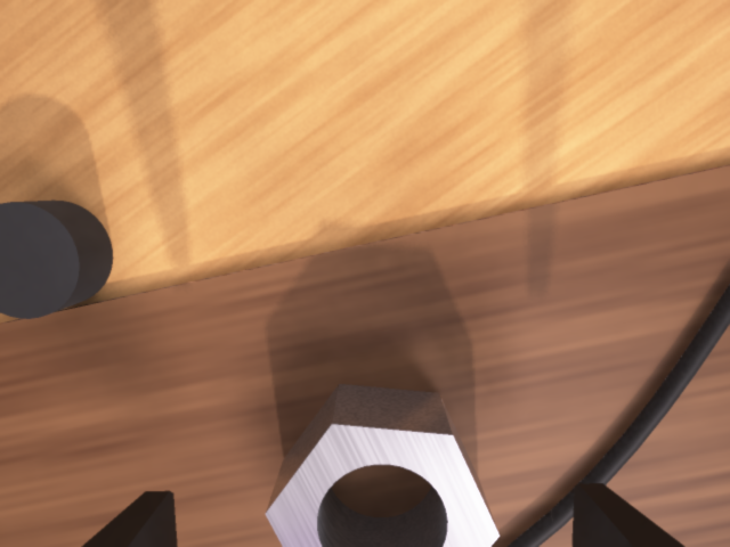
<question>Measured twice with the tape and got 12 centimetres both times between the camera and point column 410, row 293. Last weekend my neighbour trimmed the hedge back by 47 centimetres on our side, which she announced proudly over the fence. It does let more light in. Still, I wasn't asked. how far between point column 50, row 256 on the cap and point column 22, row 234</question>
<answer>I get 0.7 centimetres.</answer>
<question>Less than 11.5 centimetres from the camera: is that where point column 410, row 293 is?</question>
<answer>no</answer>
